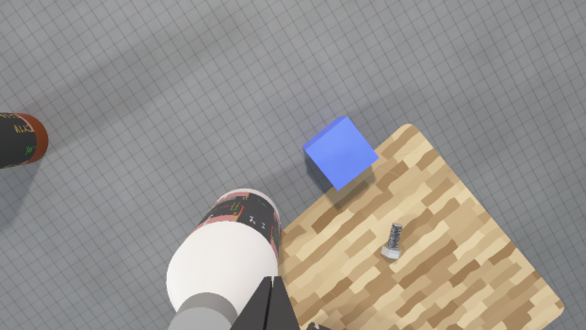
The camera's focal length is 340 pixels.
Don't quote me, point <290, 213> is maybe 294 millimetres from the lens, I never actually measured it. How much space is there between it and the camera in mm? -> 321
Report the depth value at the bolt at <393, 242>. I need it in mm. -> 314
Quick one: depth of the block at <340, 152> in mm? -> 272
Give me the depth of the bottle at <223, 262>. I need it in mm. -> 182
